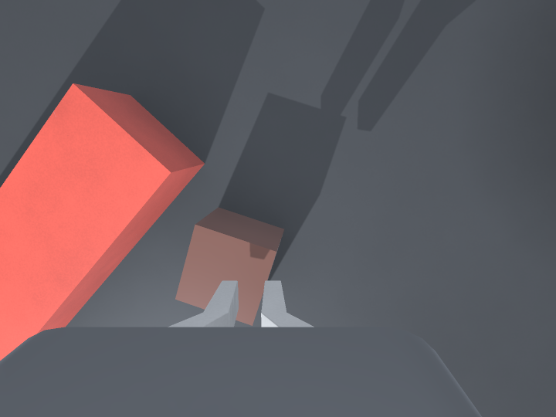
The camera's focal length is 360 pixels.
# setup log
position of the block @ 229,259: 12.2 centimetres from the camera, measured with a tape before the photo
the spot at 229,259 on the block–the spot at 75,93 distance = 7.1 centimetres
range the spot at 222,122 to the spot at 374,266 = 8.5 centimetres
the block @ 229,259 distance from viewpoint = 12.2 centimetres
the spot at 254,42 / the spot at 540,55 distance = 10.2 centimetres
